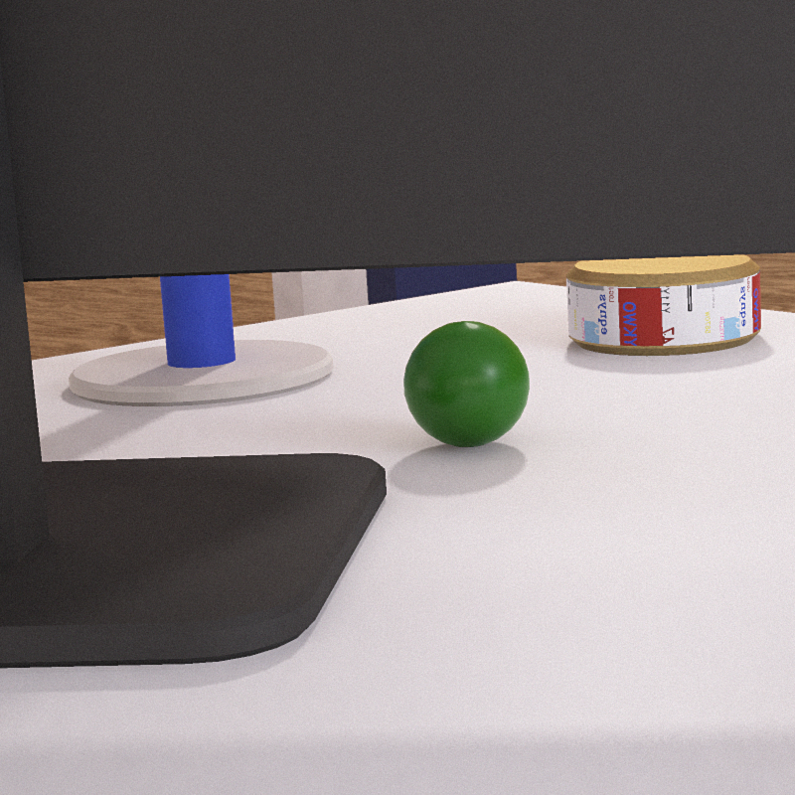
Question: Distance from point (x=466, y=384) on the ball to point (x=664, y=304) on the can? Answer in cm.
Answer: 18.6

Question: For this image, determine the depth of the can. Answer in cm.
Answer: 76.5

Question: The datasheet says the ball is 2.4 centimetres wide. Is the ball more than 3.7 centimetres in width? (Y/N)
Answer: N

